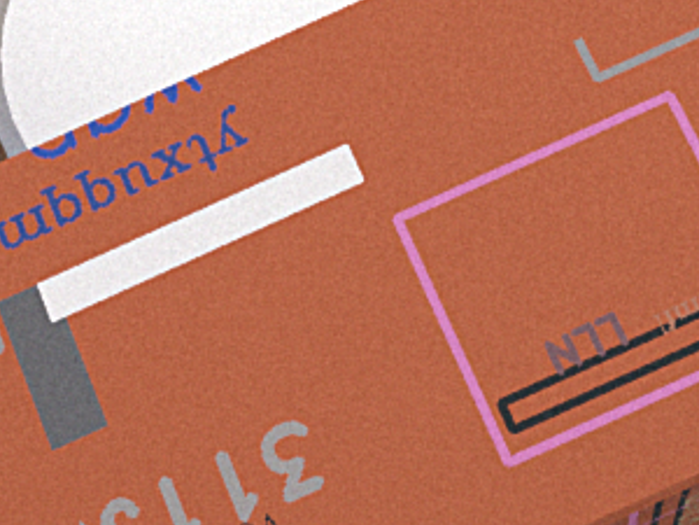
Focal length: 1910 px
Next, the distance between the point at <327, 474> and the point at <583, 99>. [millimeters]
around 46 mm
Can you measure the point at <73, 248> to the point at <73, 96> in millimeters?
around 120 mm
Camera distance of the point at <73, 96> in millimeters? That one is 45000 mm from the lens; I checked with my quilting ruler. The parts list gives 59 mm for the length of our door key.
It looks closer to 315 mm, so I'd double-check that 45000 mm.
